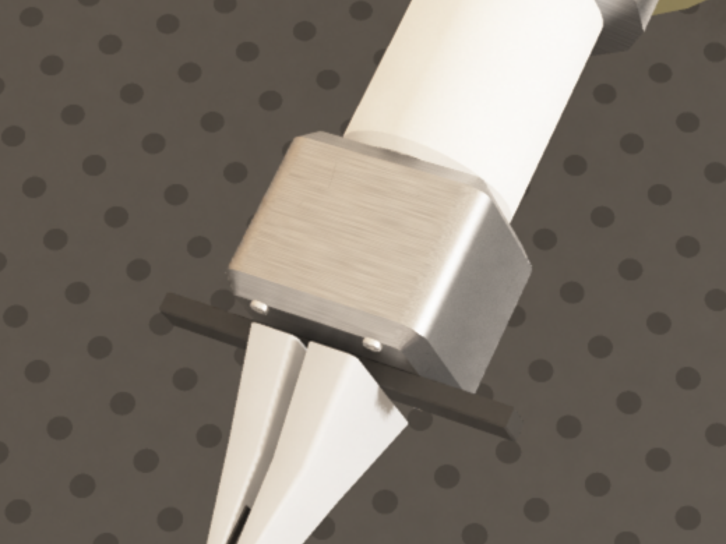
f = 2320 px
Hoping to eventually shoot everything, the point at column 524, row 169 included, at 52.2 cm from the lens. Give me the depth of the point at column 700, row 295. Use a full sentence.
The camera depth at the point at column 700, row 295 is 76.2 cm.
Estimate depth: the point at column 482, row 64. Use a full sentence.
In camera coordinates, the point at column 482, row 64 has a depth of 60.8 cm.
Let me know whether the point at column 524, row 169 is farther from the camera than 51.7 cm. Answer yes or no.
Yes
